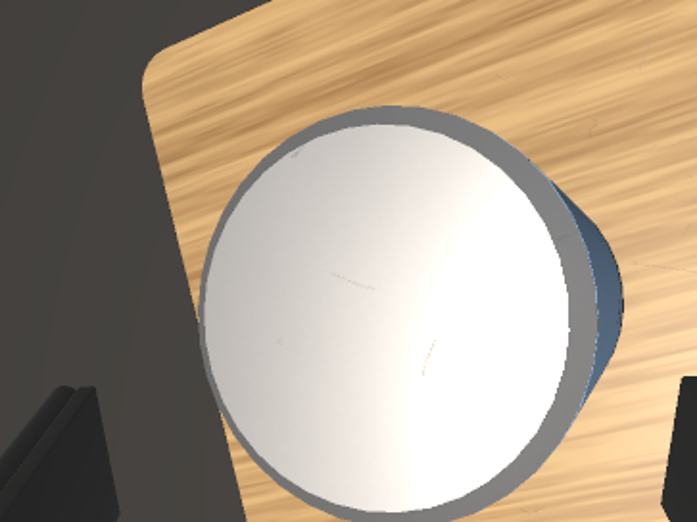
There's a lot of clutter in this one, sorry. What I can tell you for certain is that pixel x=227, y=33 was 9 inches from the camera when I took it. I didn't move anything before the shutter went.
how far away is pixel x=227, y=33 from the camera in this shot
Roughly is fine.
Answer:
9 inches.
